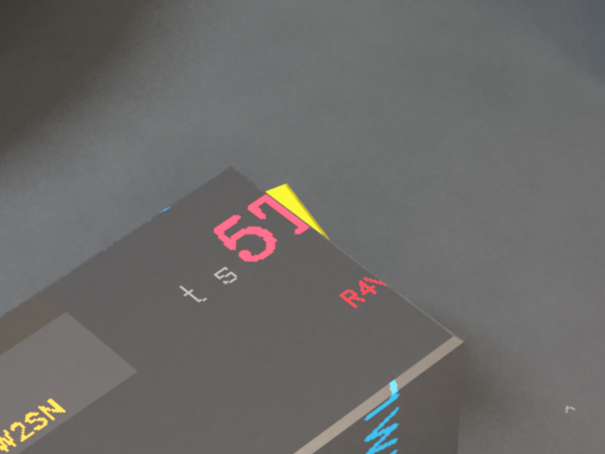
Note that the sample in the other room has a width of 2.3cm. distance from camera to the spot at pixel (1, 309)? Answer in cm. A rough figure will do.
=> 52
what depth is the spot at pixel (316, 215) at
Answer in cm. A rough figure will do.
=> 54
